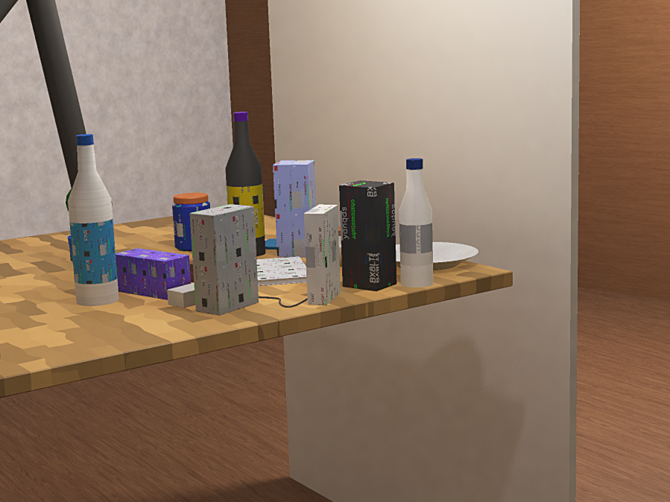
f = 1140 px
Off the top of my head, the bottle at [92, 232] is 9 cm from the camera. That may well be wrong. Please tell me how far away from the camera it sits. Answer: 199 cm
